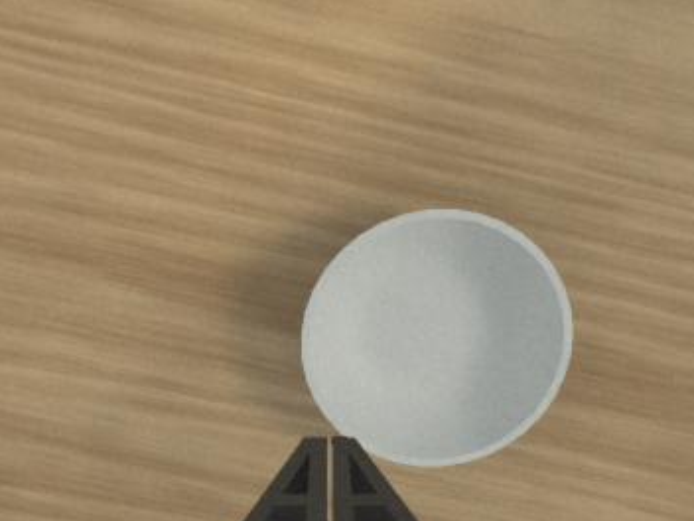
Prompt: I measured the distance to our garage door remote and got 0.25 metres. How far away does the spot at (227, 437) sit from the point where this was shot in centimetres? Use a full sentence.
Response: Seen from the camera, the spot at (227, 437) lies at a depth of 27.1 cm.

